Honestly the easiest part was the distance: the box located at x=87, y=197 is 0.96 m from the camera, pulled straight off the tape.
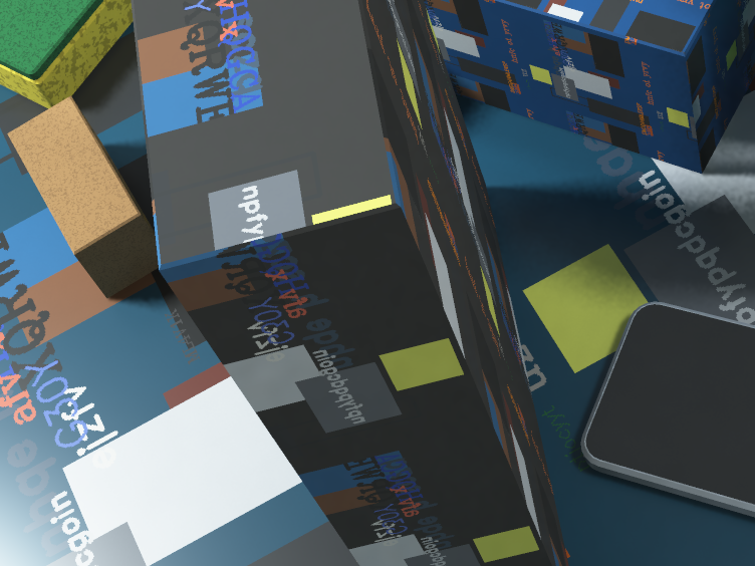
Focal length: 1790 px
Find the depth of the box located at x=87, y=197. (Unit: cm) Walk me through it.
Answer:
Depth ≈ 96.0 cm, as given
There's nothing to calculate: the depth is 96.0 cm.
